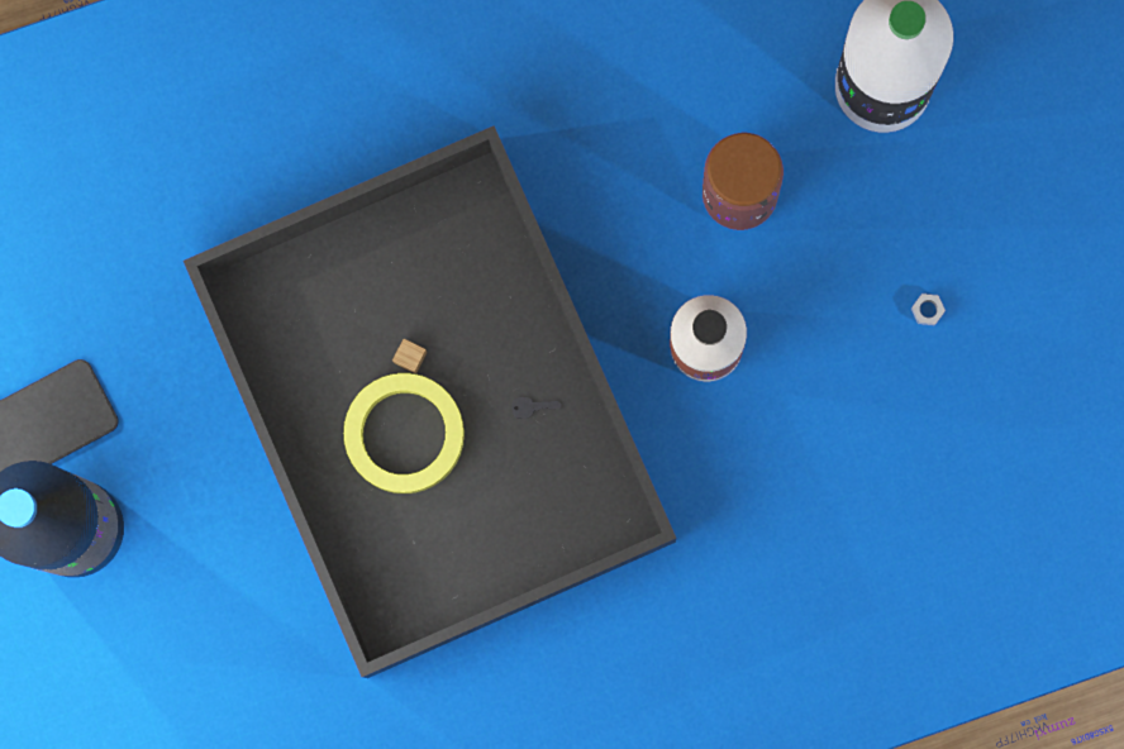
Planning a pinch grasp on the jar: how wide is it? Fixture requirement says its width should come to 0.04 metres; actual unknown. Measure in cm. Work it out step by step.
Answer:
Distance from the camera ≈ 313.3 cm
Edges: (703, 181), (781, 181)
Size in the image = 781 − 703 = 78 px
Focal length ≈ 3620 px
Real size = distance from the camera × size in the image ÷ focal length = 313.3 × 78 ÷ 3620 = 6.8 cm
